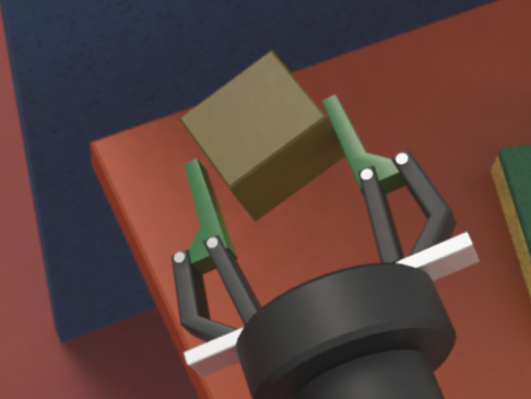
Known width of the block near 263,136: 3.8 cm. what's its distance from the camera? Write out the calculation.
Actual span = 3.8 cm (your figure)
Edges: (216, 171), (313, 99)
Span in pixels = sqrt((313 - 216)^2 + (171 - 99)^2) = 121 px
Focal length ≈ 1210 px
Distance from the camera = focal length * actual span / span in pixels = 1210 * 3.8 / 121 = 38.0 cm
